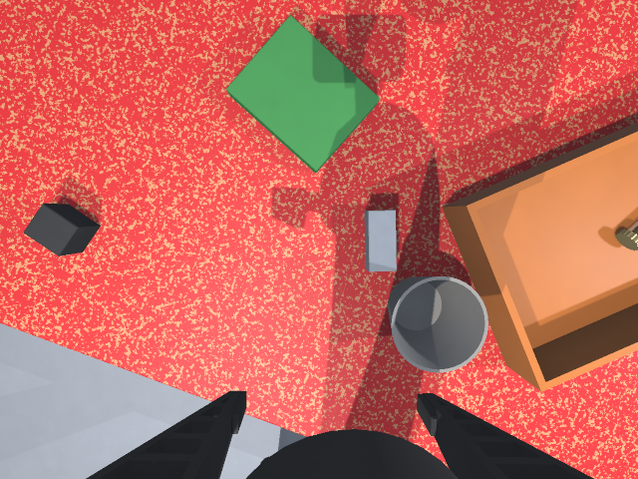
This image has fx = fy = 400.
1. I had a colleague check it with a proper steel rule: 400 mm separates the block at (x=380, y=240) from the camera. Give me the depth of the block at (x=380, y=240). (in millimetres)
400 mm
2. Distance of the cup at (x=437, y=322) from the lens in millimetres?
426 mm
